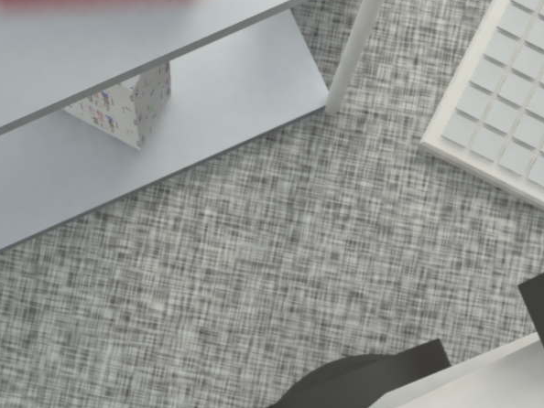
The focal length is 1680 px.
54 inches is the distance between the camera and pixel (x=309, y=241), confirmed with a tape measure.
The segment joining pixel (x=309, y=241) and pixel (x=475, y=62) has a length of 7.8 inches.
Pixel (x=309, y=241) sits 54 inches from the camera.
